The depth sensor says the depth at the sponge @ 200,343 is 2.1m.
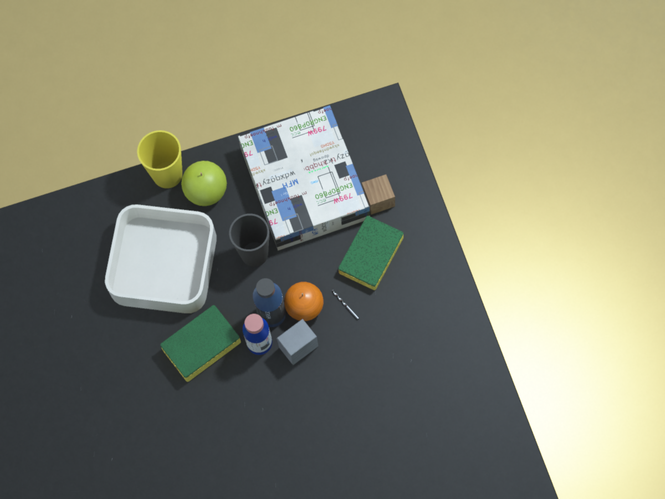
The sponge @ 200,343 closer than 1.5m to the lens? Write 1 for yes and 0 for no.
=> 0
